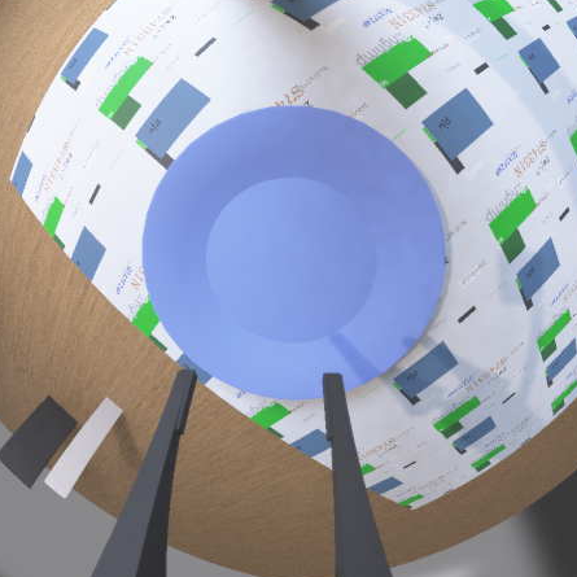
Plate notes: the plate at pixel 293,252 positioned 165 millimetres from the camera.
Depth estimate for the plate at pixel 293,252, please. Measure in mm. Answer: 165 millimetres
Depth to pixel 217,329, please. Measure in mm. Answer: 182 millimetres
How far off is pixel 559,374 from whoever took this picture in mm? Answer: 182 millimetres
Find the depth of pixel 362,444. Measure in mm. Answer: 223 millimetres
